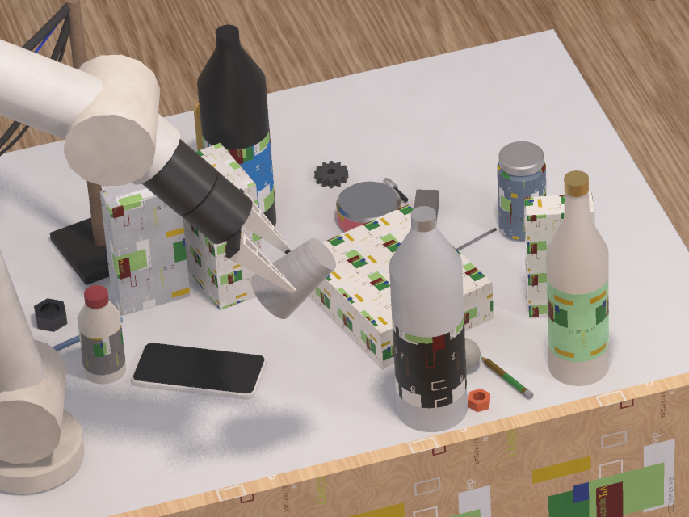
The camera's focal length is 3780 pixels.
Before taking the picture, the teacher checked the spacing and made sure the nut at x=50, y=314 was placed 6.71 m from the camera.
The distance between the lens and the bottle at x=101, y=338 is 6.49 m.
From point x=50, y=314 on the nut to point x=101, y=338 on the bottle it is 0.24 m.
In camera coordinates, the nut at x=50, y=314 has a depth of 6.71 m.
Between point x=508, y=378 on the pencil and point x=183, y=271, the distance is 0.62 m.
